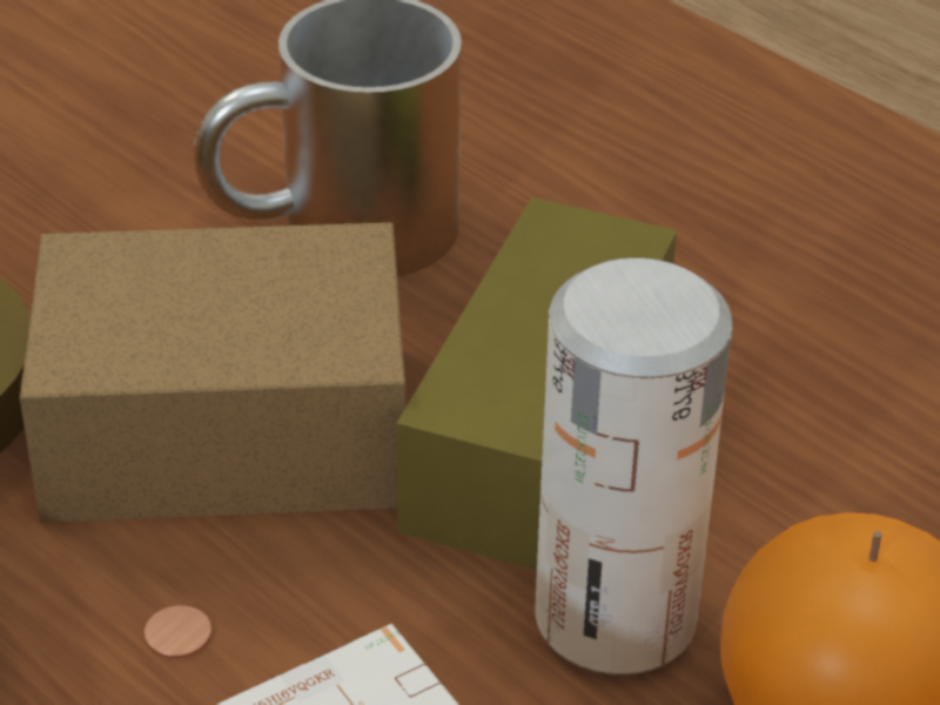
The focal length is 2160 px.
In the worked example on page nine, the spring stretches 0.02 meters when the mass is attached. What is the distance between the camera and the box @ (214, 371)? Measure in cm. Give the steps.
Actual span ~ 12.5 cm
Endpoints: (23, 379), (402, 363)
Apparent span = sqrt((402 - 23)**2 + (379 - 363)**2) = 379 px
Depth = focal length * actual span / apparent span = 2160 * 12.5 / 379 = 71.2 cm
